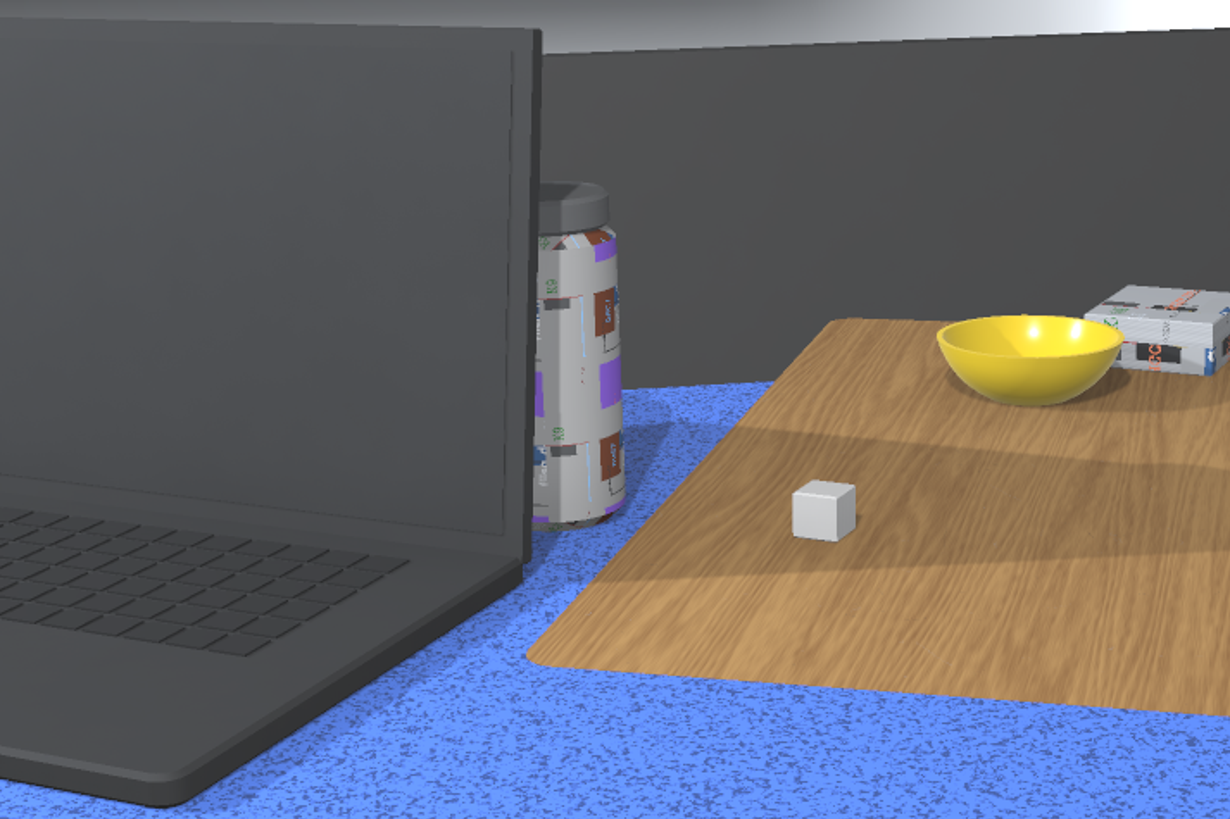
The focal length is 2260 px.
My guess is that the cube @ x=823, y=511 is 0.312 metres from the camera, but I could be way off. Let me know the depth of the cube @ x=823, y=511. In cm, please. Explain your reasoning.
True size ≈ 2.6 cm
Endpoints: (794, 511), (854, 511)
Size in the image = 854 - 794 = 60 px
Depth = focal length * true size / size in the image = 2260 * 2.6 / 60 = 97.9 cm
